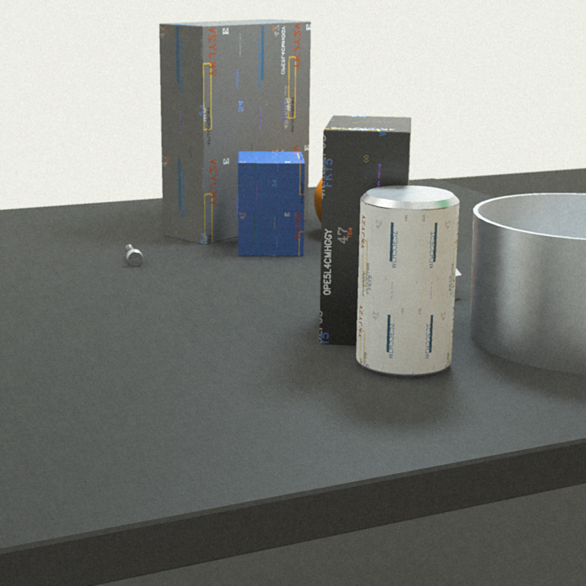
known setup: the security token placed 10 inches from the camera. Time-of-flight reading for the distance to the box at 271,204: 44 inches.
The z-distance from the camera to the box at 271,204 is 44 inches.
